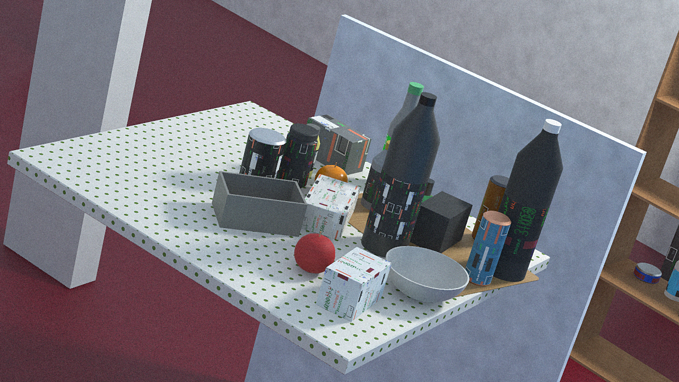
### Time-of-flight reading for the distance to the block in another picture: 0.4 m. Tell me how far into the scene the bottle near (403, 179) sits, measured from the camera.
about 2.31 m

